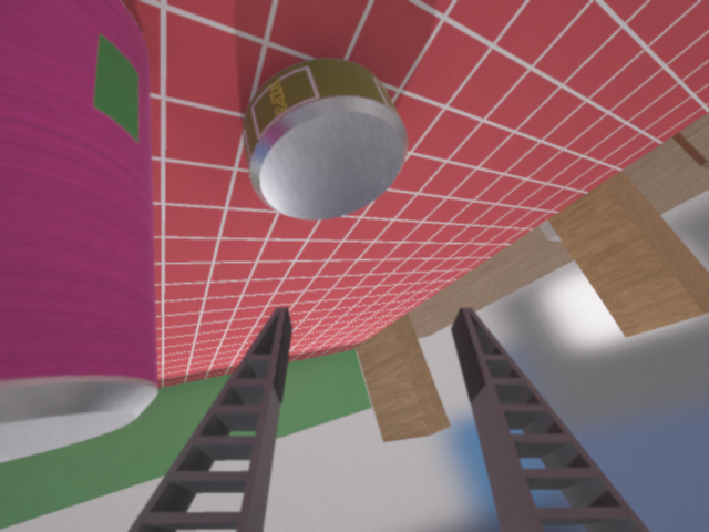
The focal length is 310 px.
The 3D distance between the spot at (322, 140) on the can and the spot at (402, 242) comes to 212 mm.
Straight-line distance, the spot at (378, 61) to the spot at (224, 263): 201 mm.
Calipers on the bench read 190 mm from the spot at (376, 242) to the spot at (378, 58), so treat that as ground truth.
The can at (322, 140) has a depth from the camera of 144 mm.
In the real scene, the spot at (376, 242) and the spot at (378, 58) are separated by 190 mm, point to point.
